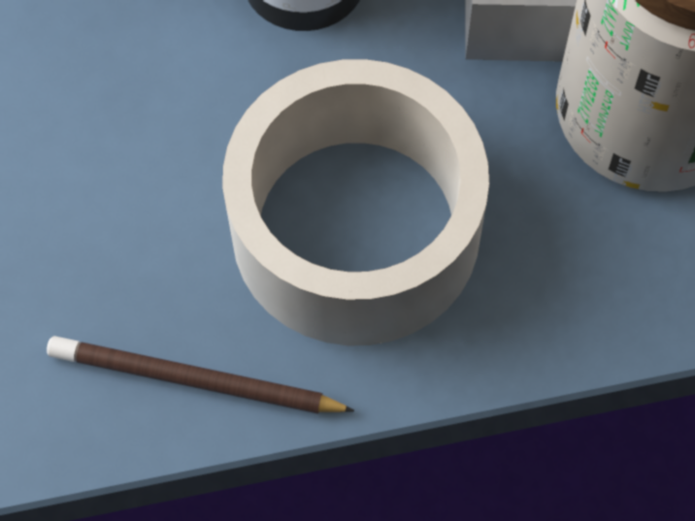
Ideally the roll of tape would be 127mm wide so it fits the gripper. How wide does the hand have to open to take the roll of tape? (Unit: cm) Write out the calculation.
Depth ≈ 58.2 cm
Opposite edges: (225, 202), (485, 202)
Size in pixels = 485 − 225 = 260 px
Focal length ≈ 1610 px
Actual size = depth × size in pixels ÷ focal length = 58.2 × 260 ÷ 1610 = 9.4 cm
